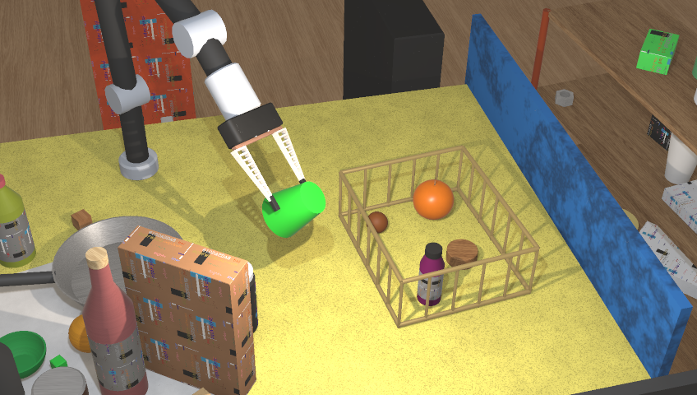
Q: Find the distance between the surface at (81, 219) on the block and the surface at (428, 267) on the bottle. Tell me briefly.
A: approx 2.2 ft
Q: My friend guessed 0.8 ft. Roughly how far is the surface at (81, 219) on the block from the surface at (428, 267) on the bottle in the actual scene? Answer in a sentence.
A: It's about 2.2 ft.
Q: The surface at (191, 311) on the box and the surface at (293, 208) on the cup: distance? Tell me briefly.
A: 0.8 ft or so.
